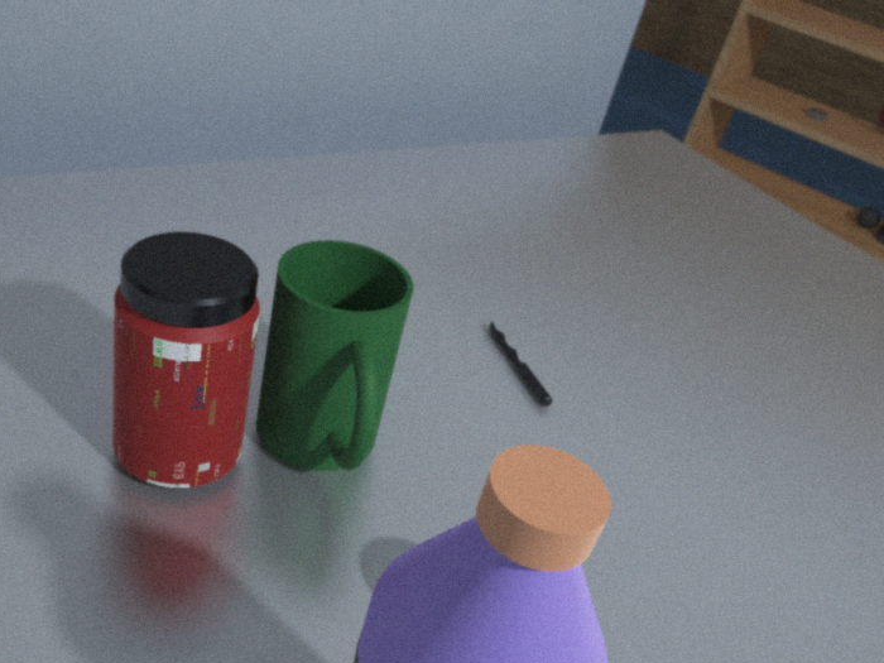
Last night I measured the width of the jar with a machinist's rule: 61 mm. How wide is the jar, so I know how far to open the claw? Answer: 61 mm.
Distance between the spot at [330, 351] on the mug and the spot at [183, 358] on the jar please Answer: About 71 mm.
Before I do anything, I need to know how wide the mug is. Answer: About 62 mm.
